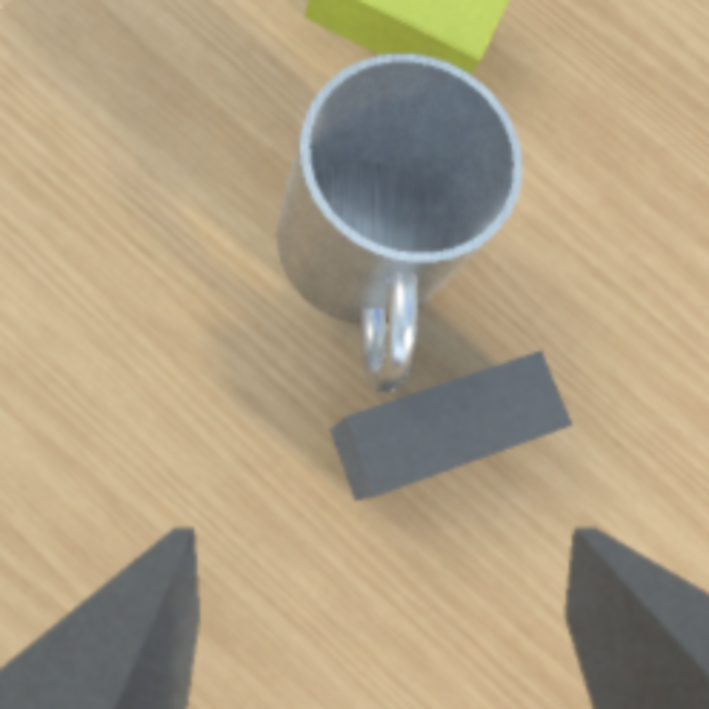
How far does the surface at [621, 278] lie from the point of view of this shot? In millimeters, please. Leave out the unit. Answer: 380
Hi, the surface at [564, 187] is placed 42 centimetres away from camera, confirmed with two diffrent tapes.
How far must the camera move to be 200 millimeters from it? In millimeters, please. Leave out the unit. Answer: 220
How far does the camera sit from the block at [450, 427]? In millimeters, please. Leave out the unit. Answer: 338
